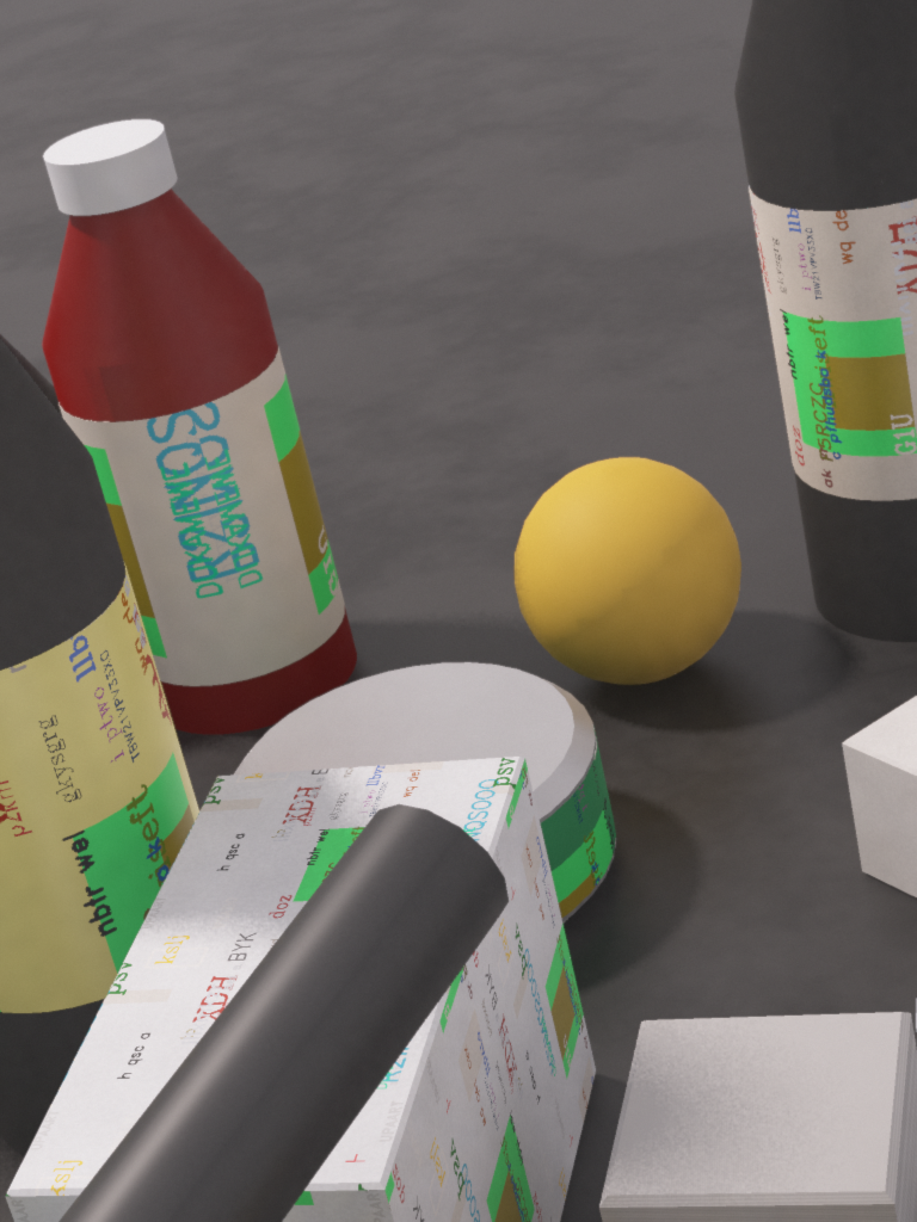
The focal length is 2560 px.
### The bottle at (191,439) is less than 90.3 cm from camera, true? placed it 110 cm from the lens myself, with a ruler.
no

